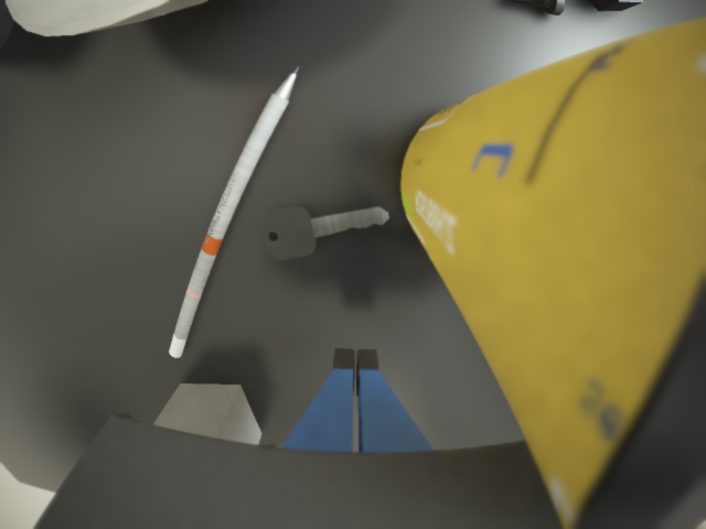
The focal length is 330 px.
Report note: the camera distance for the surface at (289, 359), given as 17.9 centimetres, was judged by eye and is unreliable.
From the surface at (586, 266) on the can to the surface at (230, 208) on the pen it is 12.3 centimetres.
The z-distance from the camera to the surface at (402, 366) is 15.1 centimetres.
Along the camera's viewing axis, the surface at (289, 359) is 15.1 centimetres out.
